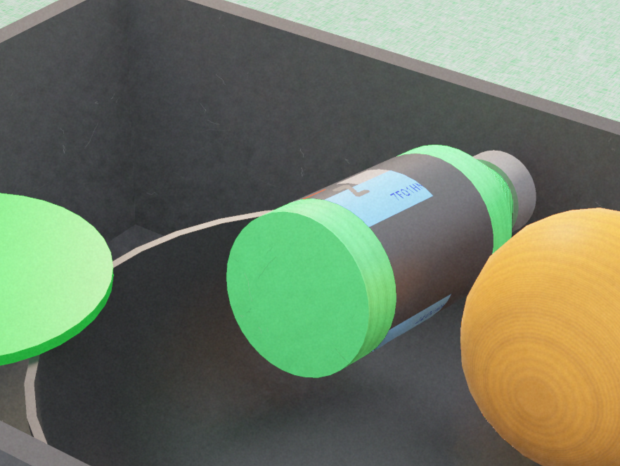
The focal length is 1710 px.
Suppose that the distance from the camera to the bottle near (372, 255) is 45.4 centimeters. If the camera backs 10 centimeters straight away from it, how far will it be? 55.4 centimeters
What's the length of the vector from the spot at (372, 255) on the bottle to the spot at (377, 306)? 1.4 centimeters
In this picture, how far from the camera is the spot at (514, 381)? 42.9 centimeters
